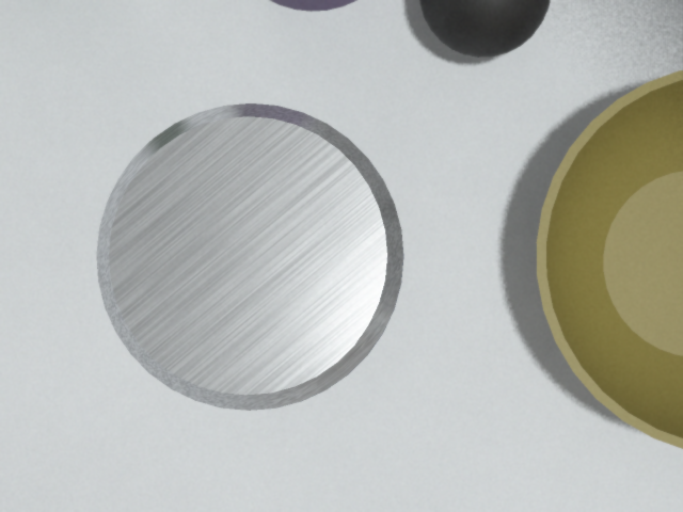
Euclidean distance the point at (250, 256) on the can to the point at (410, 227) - 119 mm
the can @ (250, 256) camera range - 239 mm
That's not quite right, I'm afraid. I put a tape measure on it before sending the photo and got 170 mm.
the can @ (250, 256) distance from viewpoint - 170 mm
